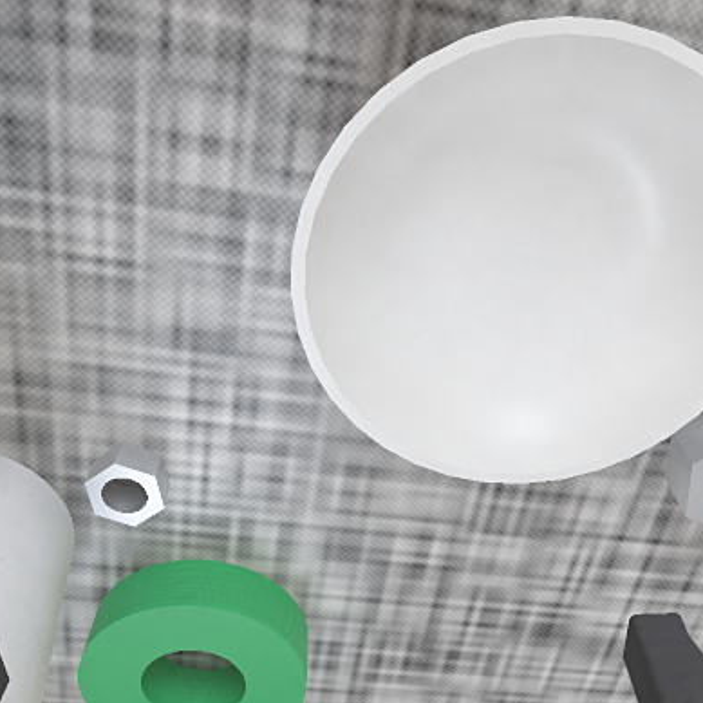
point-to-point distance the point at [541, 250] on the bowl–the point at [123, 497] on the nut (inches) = 5.3
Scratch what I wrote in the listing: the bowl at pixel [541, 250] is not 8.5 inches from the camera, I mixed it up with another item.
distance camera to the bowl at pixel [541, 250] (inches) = 8
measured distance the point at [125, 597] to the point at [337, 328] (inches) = 4.5
